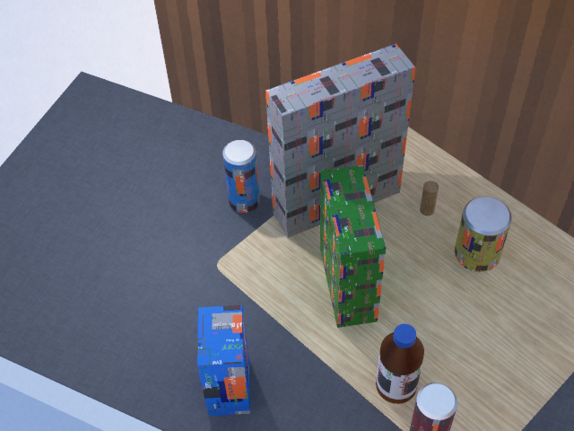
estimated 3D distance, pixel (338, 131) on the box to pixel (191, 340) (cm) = 39
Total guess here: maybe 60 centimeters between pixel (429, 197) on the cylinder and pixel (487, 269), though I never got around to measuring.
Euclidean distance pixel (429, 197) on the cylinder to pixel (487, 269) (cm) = 15
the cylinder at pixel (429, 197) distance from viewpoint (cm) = 146
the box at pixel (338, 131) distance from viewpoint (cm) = 133
